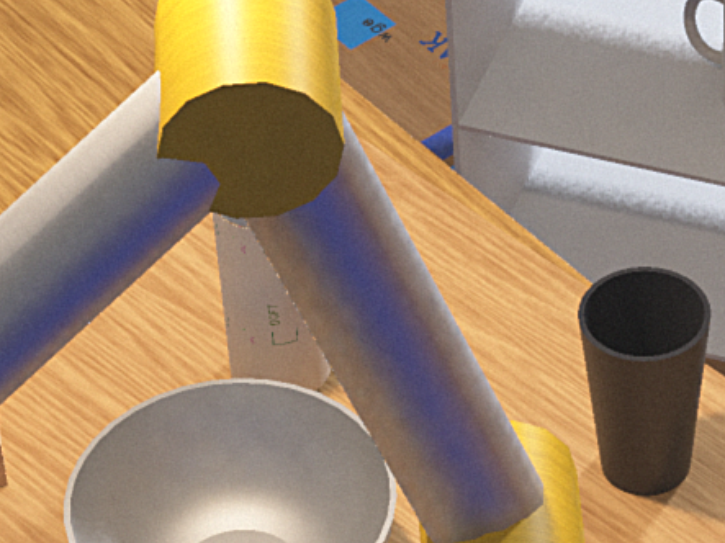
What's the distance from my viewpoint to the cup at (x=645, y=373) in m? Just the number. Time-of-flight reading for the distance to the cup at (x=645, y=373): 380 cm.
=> 3.8
